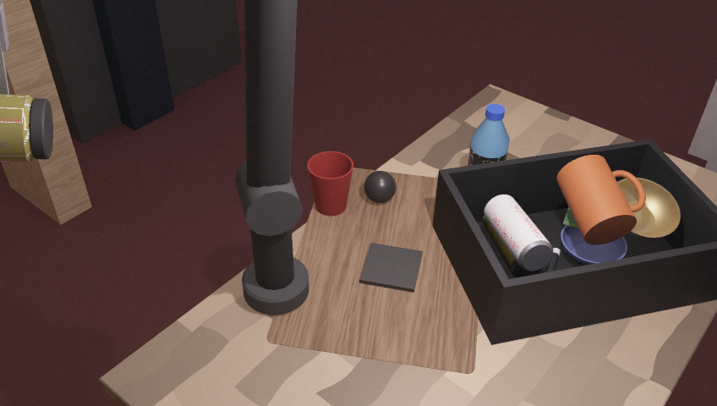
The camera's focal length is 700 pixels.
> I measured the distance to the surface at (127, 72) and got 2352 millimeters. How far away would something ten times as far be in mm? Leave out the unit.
23520
